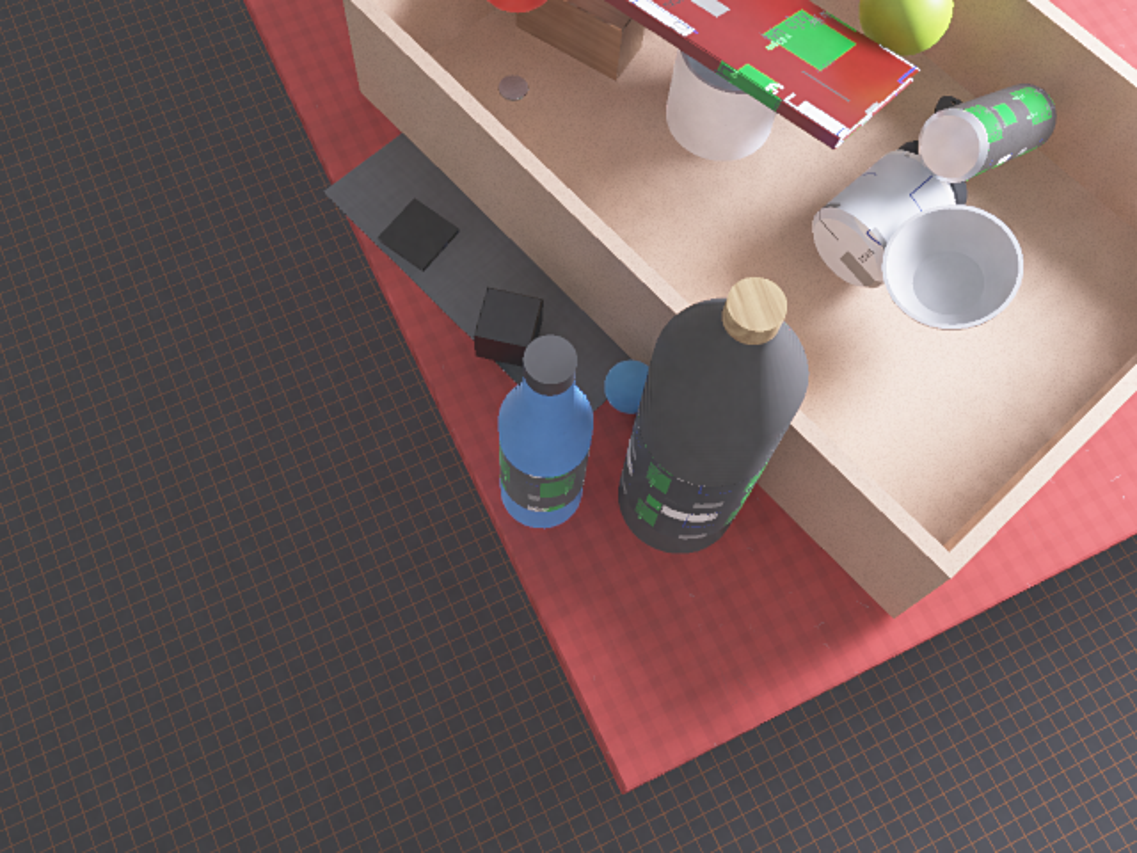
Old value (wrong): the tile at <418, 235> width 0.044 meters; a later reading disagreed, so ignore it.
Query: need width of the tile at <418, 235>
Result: 0.046 meters.
